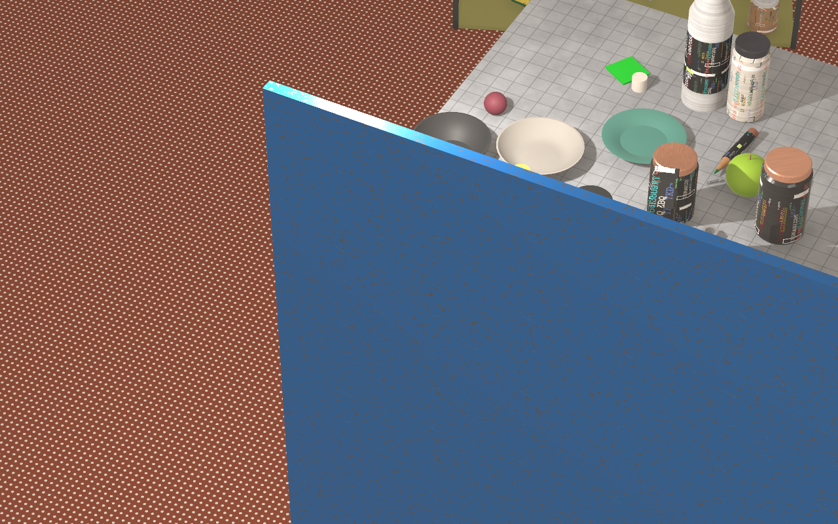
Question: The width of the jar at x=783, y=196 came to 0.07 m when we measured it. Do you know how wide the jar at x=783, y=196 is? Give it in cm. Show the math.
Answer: Actual size ≈ 7.0 cm, as given
There's nothing to calculate: the width is 7.0 cm.
